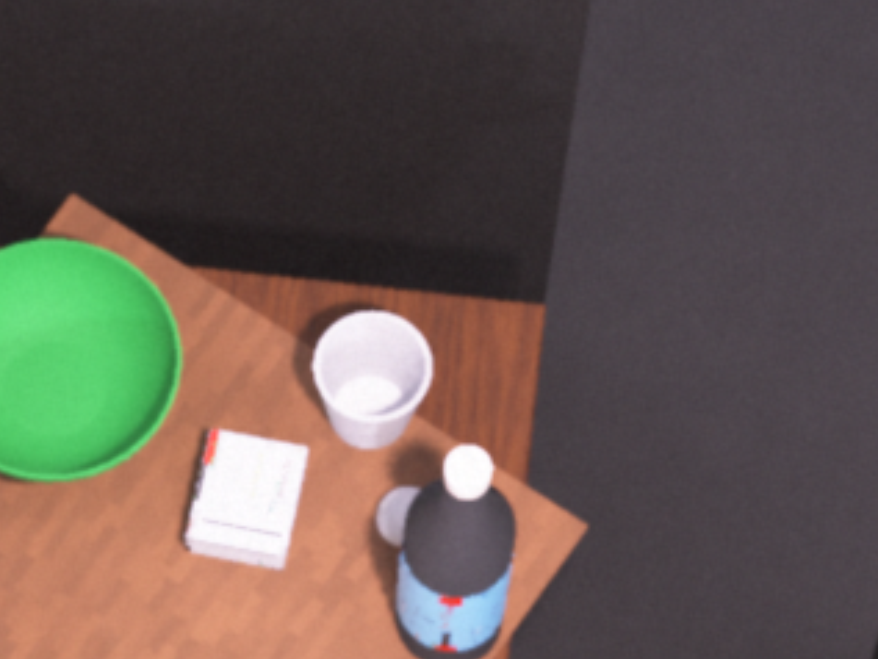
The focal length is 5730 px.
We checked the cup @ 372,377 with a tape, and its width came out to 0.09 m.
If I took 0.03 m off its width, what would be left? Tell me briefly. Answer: That comes to 0.06 m.
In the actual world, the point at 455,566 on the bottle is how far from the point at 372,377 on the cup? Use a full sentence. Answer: The point at 455,566 on the bottle and the point at 372,377 on the cup are 0.33 m apart.
